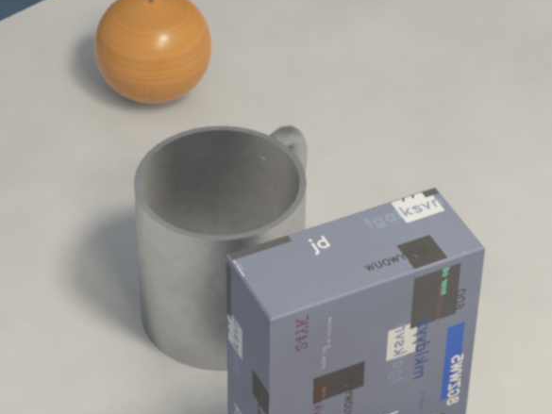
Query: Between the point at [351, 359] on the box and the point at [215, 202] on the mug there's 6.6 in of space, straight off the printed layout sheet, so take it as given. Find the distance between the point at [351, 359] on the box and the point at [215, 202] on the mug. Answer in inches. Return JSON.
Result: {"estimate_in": 6.6}
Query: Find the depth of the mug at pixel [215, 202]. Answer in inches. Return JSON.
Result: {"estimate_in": 29.8}
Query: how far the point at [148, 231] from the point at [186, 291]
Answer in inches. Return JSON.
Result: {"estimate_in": 1.1}
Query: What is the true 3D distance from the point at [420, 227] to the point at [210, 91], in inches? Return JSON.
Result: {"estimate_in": 10.7}
